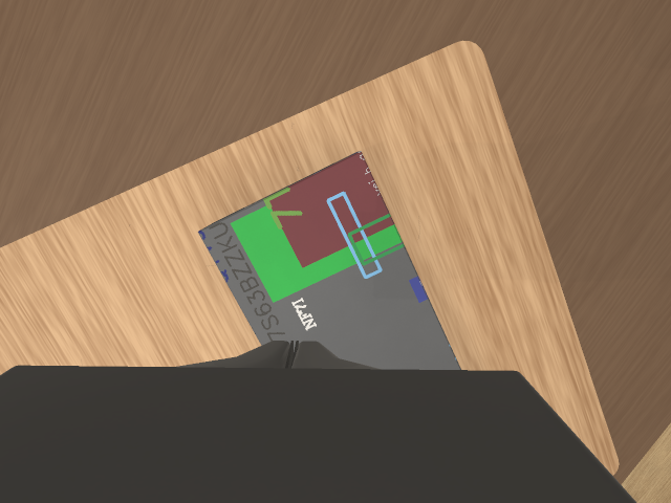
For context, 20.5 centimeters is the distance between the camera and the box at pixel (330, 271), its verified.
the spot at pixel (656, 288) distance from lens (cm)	24.4
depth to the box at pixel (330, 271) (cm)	20.5
